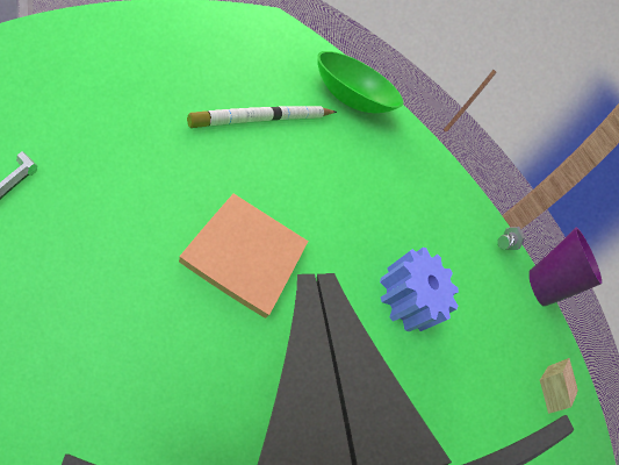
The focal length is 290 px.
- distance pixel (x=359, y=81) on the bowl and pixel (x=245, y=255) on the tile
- About 285 mm
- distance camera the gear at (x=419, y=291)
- About 156 mm
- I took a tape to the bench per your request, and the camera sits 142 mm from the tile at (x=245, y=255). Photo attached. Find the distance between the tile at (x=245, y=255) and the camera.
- 142 mm
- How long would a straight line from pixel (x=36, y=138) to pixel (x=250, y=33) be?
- About 299 mm
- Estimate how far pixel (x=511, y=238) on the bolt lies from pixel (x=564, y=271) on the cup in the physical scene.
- About 79 mm
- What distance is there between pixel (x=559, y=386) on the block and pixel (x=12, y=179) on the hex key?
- About 449 mm
